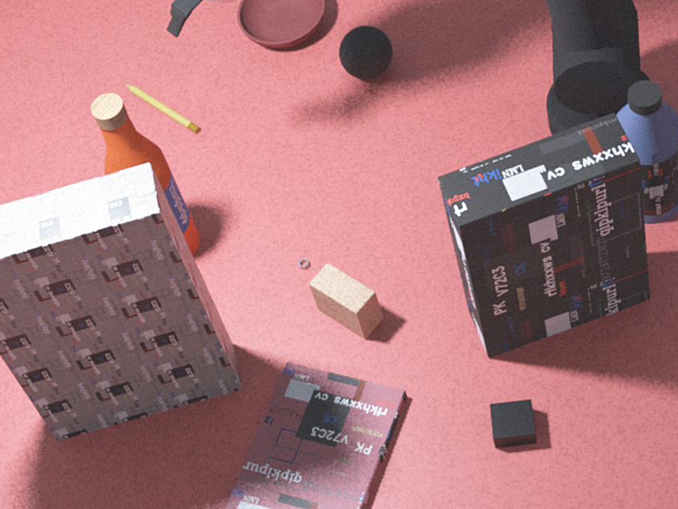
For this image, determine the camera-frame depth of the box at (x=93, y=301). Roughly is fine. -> The box at (x=93, y=301) sits about 1.5 metres away.
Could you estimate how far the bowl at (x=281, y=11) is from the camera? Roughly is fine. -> I'd estimate 2 metres.
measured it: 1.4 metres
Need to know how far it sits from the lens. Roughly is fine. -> The camera is 1.4 metres from the bowl at (x=281, y=11).
